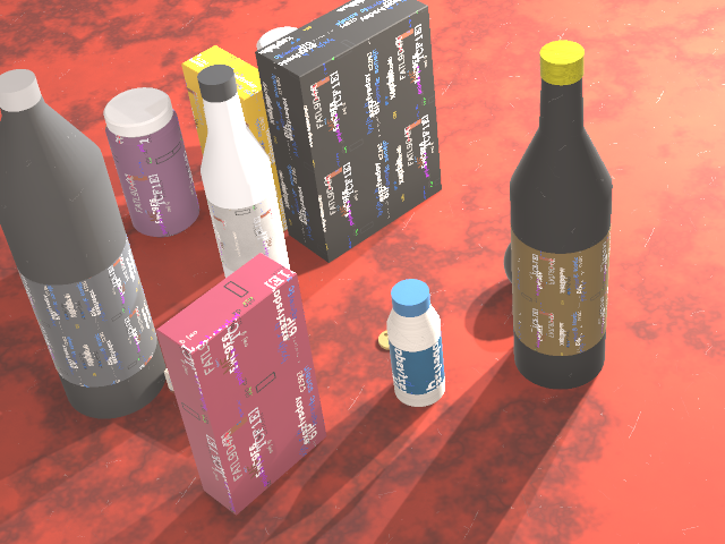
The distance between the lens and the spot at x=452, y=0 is 1497 millimeters.
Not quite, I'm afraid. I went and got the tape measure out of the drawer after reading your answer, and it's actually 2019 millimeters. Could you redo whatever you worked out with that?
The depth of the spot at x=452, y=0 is 2019 millimeters.
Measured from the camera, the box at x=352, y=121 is 1478 millimeters away.
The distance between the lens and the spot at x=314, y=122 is 1435 millimeters.
